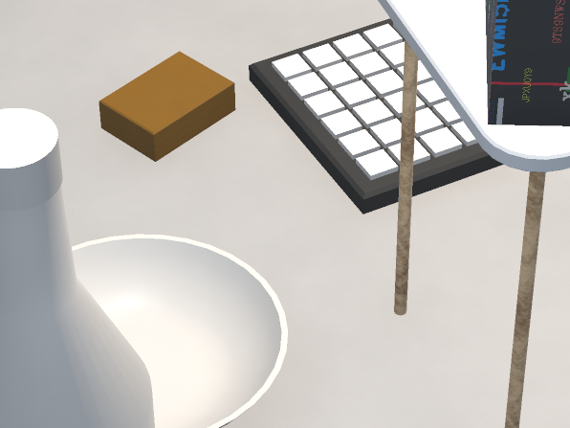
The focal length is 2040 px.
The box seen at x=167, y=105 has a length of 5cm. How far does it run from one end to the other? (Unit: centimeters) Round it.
5cm

